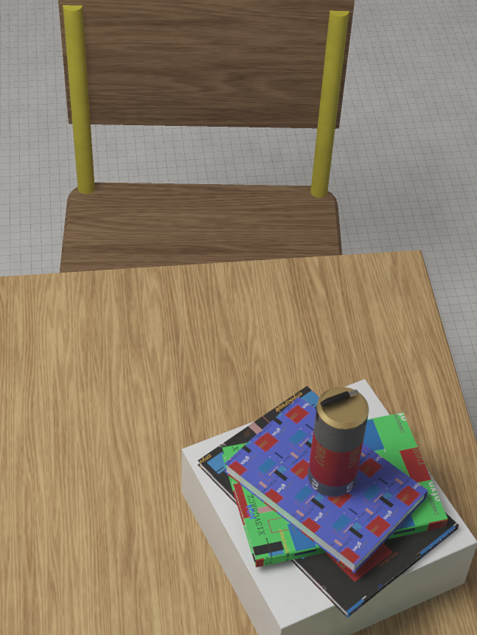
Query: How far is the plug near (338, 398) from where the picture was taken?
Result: 1.32 metres.
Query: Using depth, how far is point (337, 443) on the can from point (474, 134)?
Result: About 1.74 metres apart.
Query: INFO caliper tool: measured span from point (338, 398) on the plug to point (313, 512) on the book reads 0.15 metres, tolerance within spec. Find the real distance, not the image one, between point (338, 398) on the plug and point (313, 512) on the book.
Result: The answer is 0.15 metres.
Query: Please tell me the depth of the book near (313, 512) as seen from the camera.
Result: 1.39 metres from the camera.
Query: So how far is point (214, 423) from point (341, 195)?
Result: It comes to 1.24 metres.
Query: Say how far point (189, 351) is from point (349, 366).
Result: 0.21 metres
